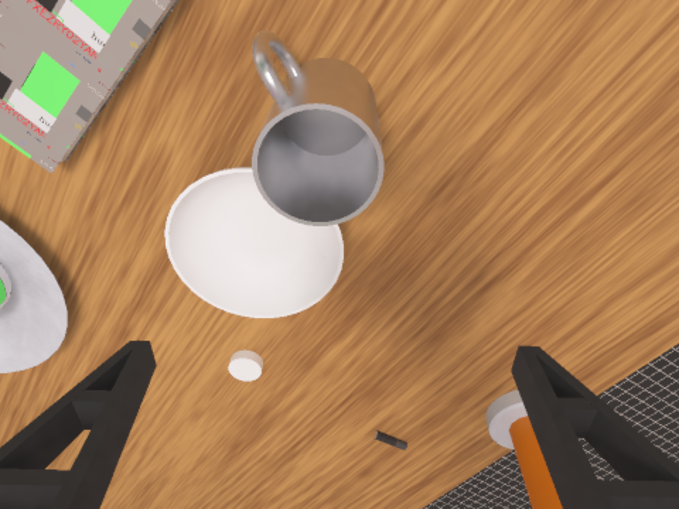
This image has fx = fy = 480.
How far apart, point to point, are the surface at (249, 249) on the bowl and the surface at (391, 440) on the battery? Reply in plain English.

My estimate is 31.1 cm.

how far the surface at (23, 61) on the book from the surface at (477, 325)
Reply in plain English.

I'd say 44.7 cm.

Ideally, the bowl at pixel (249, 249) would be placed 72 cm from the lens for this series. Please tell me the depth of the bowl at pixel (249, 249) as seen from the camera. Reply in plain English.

The bowl at pixel (249, 249) sits about 44.1 cm away.

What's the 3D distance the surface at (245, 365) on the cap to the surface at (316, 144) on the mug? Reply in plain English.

Approximately 26 cm.

